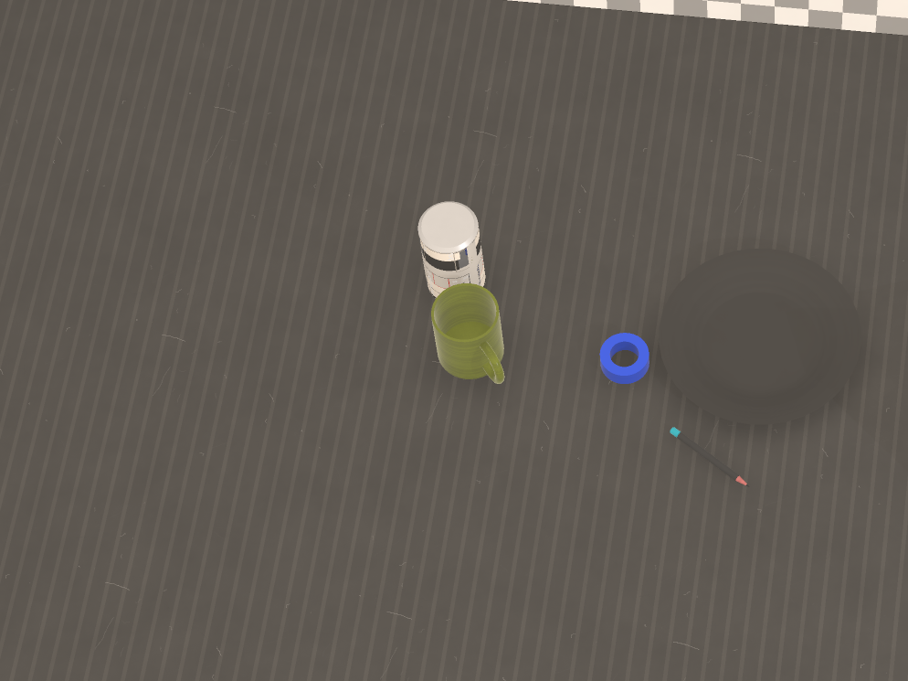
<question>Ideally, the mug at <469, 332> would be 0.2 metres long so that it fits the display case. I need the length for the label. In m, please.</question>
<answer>0.1 metres</answer>
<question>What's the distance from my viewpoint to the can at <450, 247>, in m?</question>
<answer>3.4 metres</answer>
